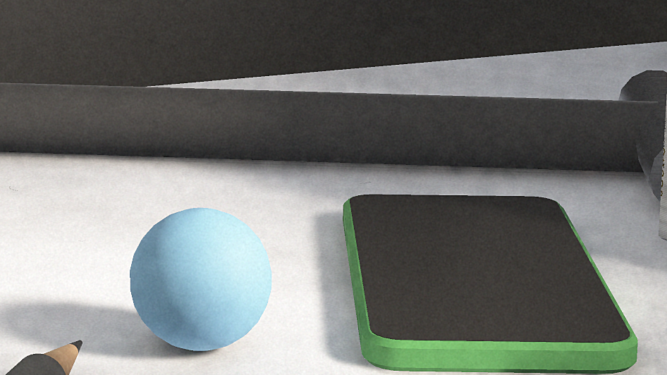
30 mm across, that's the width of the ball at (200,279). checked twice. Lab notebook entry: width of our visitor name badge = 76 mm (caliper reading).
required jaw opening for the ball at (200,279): 30 mm.
